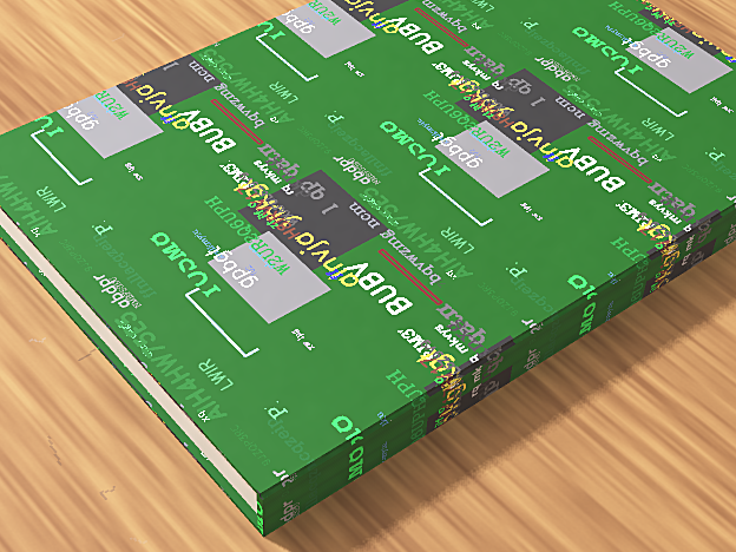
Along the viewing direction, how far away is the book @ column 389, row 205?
The camera is 13.6 inches from the book @ column 389, row 205.
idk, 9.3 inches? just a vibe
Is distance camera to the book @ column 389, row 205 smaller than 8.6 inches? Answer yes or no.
No.
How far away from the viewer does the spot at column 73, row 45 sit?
The depth is 16.1 inches.
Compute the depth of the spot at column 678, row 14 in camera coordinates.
17 inches or so.
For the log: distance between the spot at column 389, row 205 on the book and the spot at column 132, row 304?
Somewhere around 2.7 inches.
